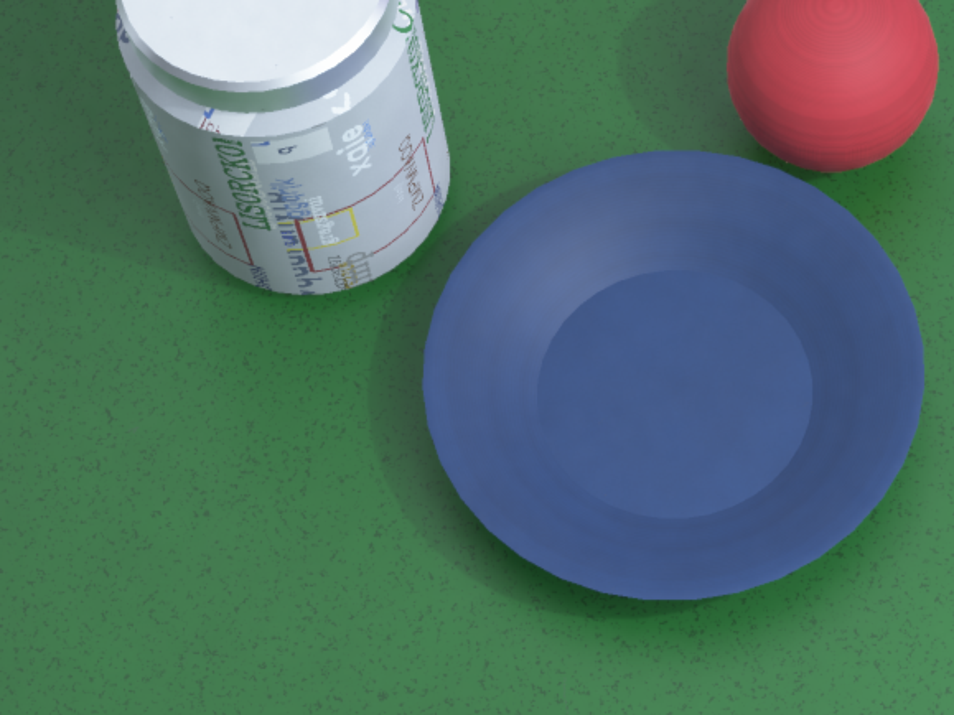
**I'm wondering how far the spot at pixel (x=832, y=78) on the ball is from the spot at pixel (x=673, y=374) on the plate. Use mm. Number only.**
104

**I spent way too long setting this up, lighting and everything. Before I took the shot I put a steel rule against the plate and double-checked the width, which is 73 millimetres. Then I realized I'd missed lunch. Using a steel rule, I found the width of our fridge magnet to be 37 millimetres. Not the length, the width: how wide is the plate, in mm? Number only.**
73

